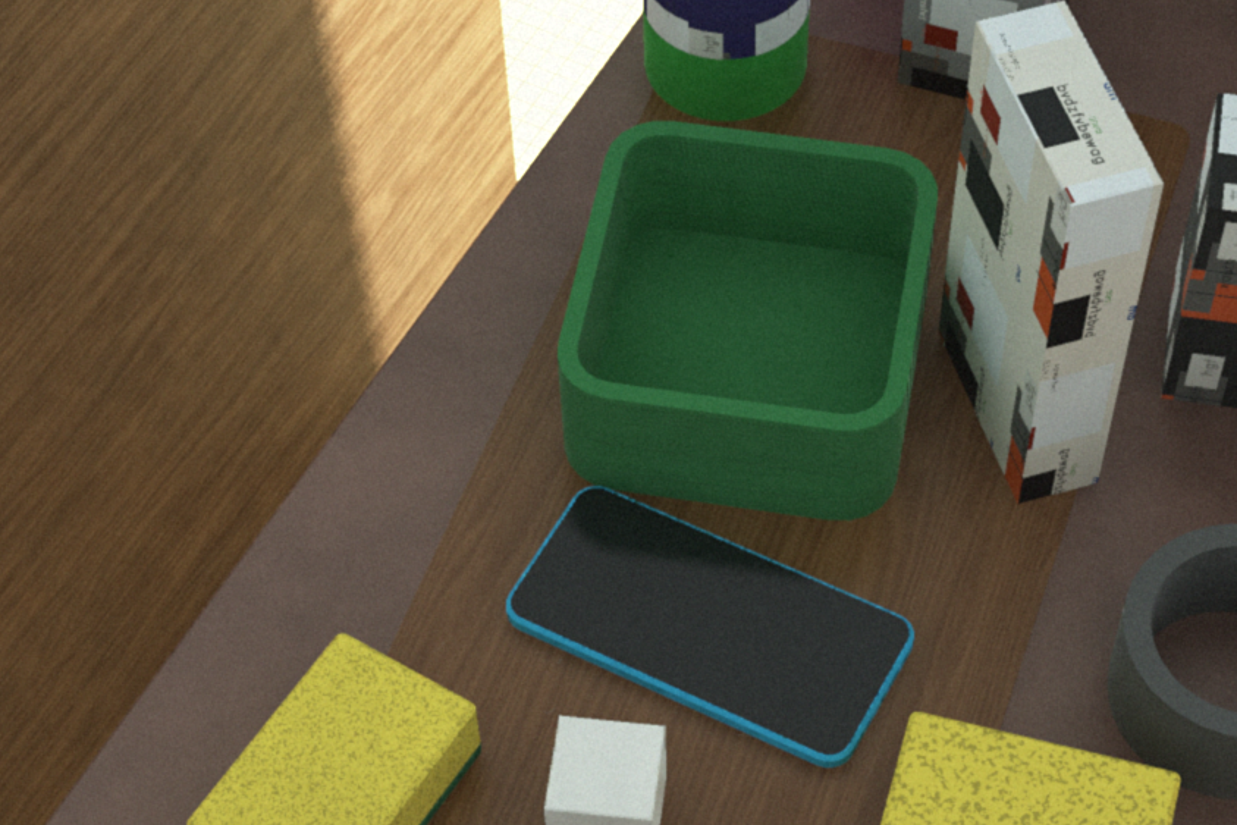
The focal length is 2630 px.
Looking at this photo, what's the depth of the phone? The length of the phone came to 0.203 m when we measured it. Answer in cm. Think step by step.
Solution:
Real span ≈ 20.3 cm, as given
Endpoints: (542, 546), (883, 701)
Apparent span = √((883 − 542)² + (701 − 546)²) = 375 px
Depth = focal length × real span / apparent span = 2630 × 20.3 / 375 = 142.4 cm
